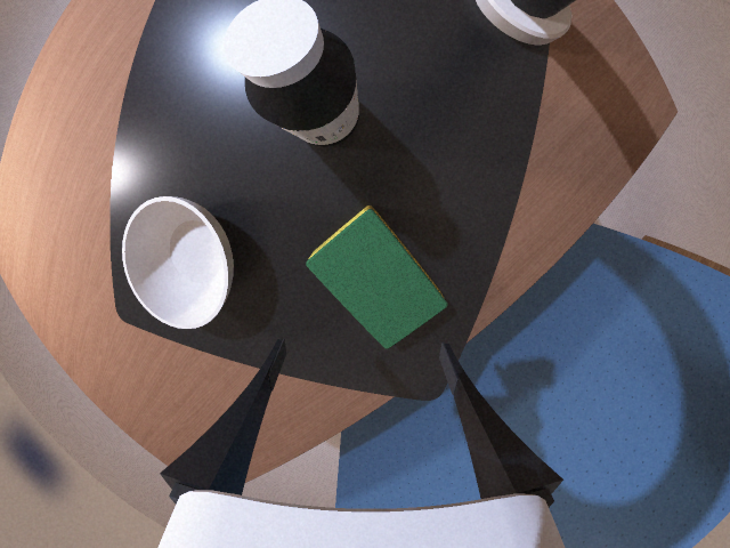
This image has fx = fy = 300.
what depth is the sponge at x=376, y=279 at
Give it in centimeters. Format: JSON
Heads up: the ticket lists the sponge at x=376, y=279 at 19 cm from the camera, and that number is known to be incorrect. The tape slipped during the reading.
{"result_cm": 20.4}
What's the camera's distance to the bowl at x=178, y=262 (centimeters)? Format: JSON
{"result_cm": 22.5}
